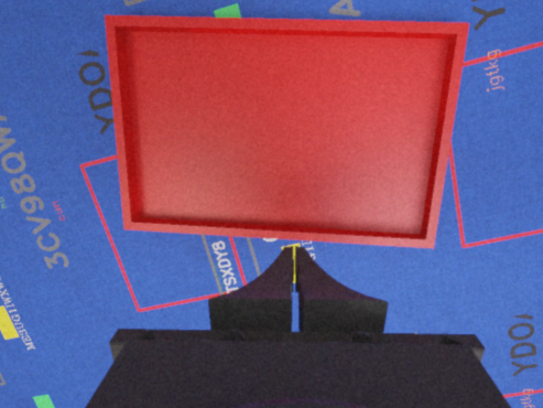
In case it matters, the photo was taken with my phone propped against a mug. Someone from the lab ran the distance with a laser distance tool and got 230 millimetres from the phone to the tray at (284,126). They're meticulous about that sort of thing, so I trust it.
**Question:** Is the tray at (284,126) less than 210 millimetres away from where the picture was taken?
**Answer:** No.

